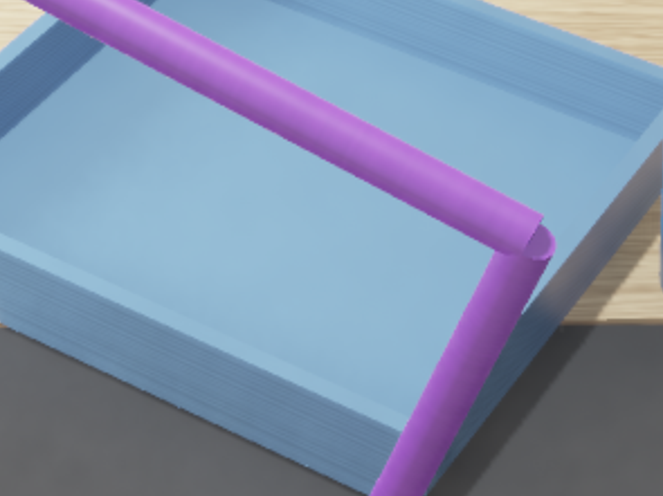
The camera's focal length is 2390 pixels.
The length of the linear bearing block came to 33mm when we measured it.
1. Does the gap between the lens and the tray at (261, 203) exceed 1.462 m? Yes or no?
No.
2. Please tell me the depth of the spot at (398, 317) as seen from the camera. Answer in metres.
Approximately 0.874 m.
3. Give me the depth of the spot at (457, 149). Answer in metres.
Approximately 0.95 m.
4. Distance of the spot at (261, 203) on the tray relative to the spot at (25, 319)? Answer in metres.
Approximately 0.113 m.
